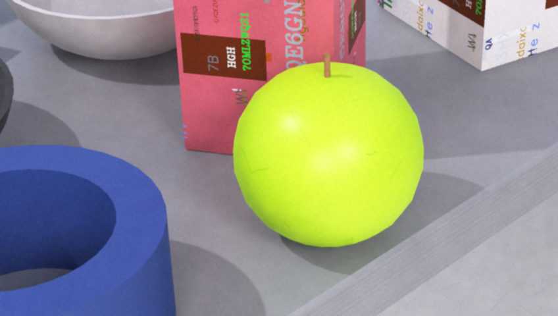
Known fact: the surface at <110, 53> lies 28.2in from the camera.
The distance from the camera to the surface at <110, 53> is 28.2in.
